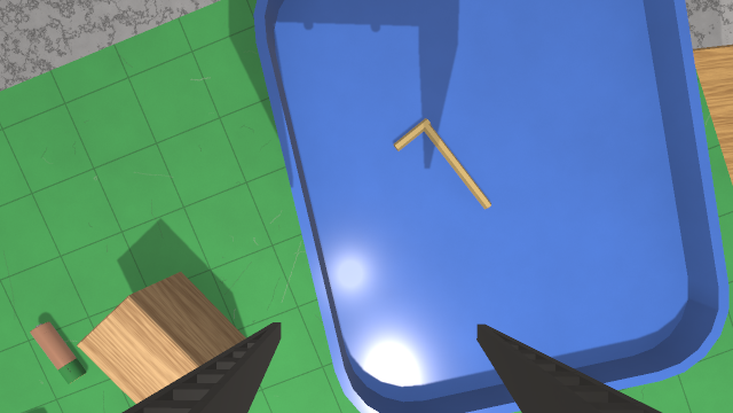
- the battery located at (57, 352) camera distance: 0.21m
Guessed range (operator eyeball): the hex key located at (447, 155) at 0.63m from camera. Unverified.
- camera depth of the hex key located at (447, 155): 0.2m
